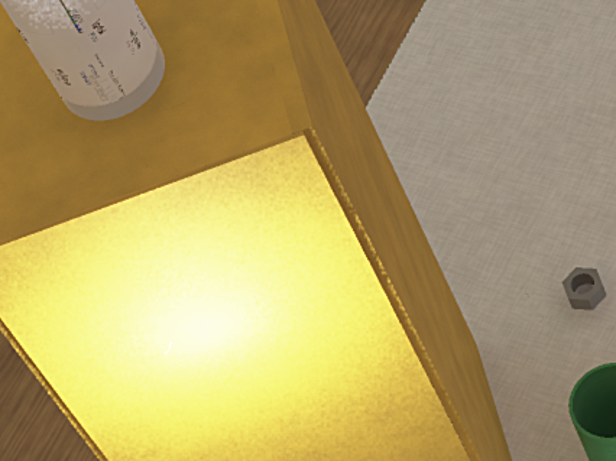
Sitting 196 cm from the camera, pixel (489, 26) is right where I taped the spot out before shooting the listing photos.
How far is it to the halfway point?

98 cm

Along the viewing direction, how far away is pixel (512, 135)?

190 cm

